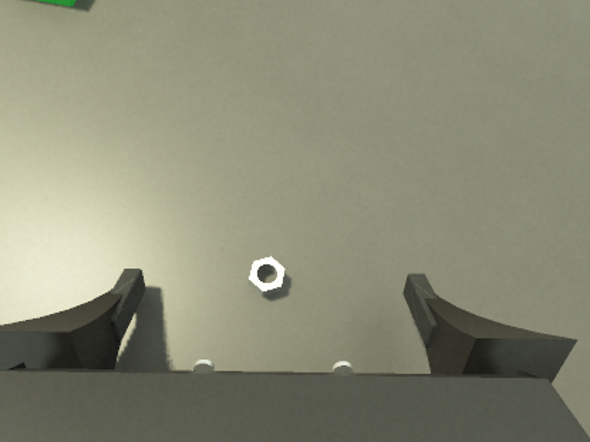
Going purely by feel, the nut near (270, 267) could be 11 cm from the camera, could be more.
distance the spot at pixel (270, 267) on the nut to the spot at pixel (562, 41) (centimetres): 25
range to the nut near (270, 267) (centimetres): 15
